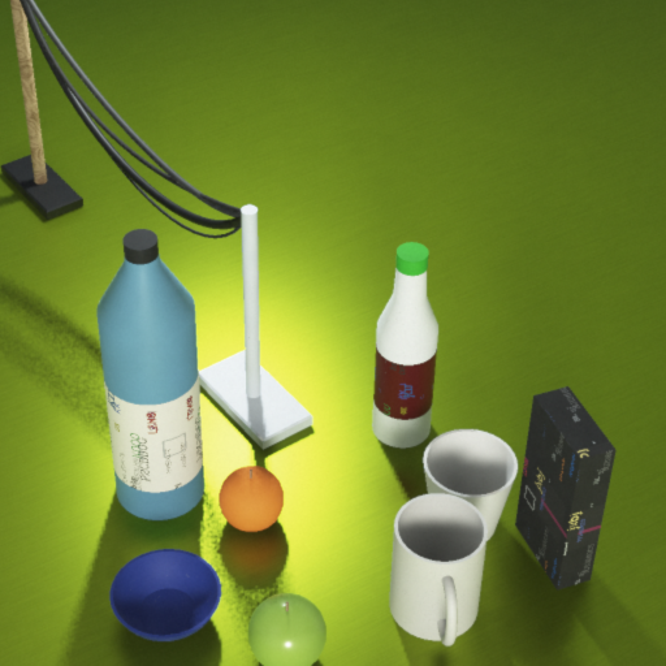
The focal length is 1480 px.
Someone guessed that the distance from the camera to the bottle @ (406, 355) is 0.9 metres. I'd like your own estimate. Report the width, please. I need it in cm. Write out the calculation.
Distance ~ 143.4 cm
Opposite edges: (376, 343), (435, 346)
Size in pixels = sqrt((435 - 376)**2 + (346 - 343)**2) = 59 px
Real size = distance * size in pixels / focal length = 143.4 * 59 / 1480 = 5.7 cm
